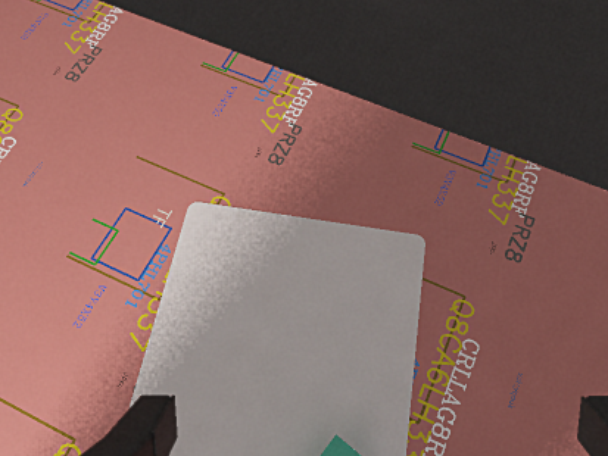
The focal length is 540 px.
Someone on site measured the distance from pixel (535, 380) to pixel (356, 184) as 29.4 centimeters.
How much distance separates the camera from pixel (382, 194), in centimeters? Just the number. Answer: 65.5
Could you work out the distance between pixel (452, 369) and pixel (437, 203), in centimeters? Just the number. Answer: 19.6
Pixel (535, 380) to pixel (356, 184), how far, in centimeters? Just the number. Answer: 29.4
